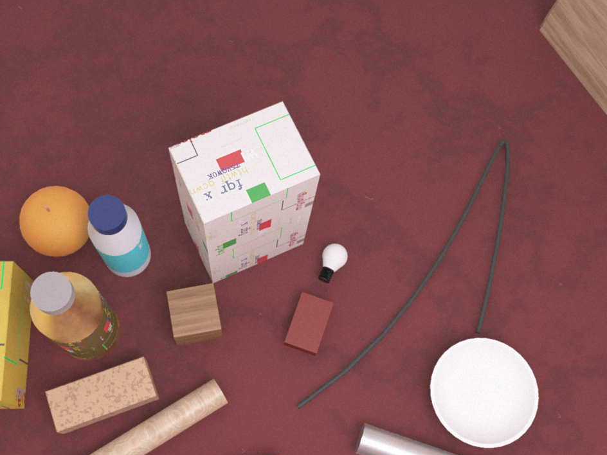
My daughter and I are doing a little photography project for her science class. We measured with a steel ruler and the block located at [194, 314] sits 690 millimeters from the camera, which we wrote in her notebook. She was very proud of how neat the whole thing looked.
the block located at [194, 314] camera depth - 690 millimeters
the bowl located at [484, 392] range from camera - 725 millimeters
